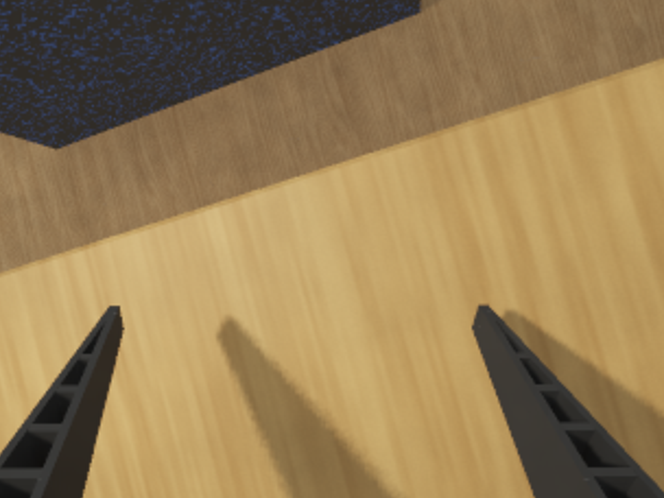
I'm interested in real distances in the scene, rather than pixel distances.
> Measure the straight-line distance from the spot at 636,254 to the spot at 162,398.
Close to 161 millimetres.
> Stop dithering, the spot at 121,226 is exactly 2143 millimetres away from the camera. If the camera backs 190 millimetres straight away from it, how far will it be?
That would be 2333 millimetres.
